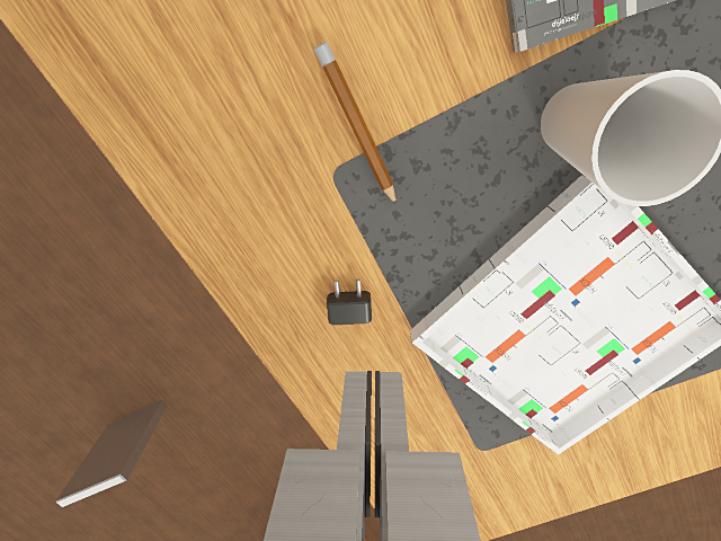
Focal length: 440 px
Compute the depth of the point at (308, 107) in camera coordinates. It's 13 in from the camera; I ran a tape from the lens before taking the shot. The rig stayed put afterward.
13 in
